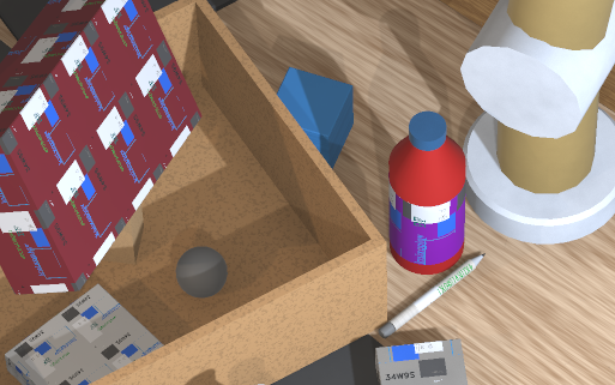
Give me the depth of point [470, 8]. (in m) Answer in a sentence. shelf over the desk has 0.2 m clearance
Point [470, 8] is at a depth of 4.24 m.
